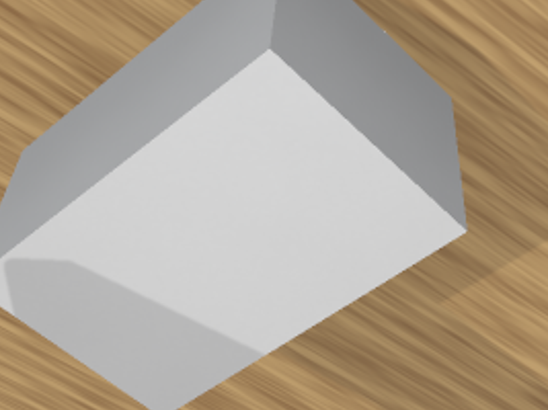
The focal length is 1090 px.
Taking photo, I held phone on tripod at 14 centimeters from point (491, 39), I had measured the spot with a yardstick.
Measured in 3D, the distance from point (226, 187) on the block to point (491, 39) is 4.2 centimeters.
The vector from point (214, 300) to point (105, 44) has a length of 3.7 centimeters.
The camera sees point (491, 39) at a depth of 14 centimeters.
